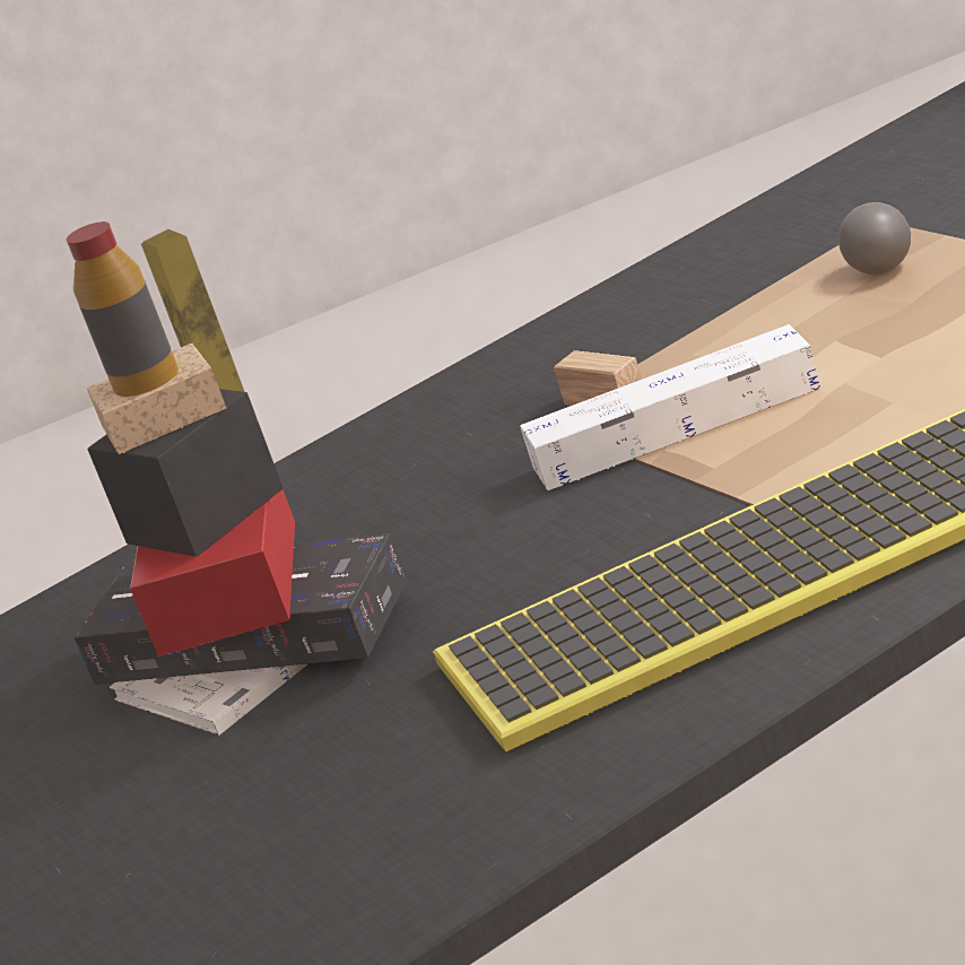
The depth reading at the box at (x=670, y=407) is 174 cm.
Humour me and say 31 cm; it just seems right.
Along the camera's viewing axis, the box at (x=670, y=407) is 174 cm out.
